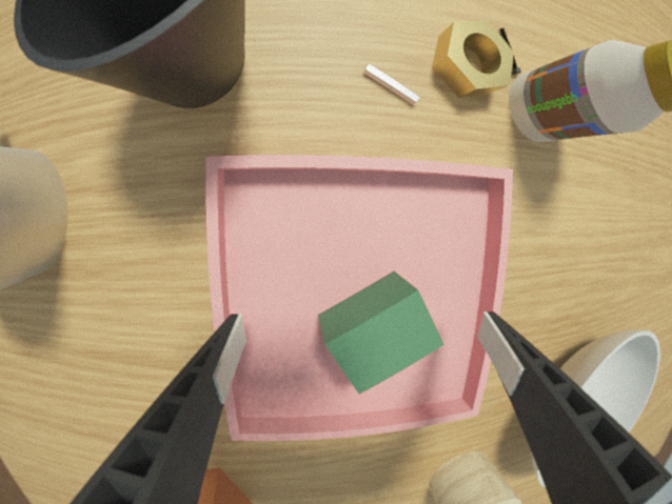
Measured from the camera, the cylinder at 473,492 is 17.5 cm away.
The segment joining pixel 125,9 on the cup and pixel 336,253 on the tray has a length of 15.4 cm.
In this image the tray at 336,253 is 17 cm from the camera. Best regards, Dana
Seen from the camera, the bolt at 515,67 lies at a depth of 16.3 cm.
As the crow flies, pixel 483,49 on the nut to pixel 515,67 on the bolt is 2.7 cm.
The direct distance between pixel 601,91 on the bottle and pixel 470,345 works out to 16.3 cm.
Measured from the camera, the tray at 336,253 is 17 cm away.
